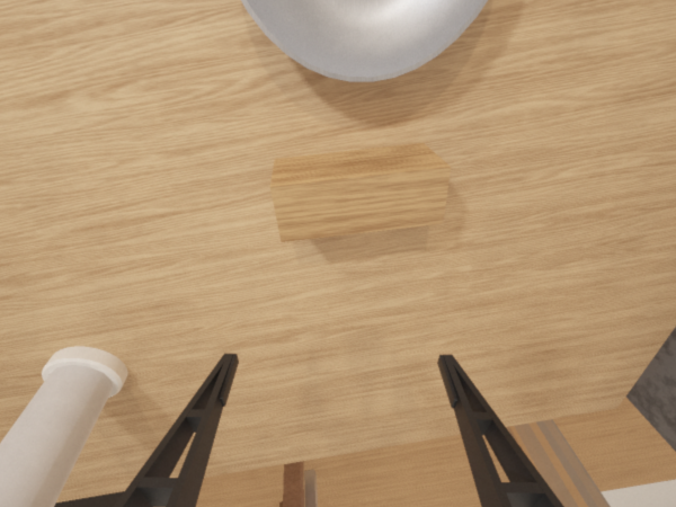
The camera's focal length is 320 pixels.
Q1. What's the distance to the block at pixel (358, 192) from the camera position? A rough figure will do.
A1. 24 cm

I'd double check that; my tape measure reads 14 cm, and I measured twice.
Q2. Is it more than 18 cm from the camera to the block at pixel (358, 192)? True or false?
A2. False

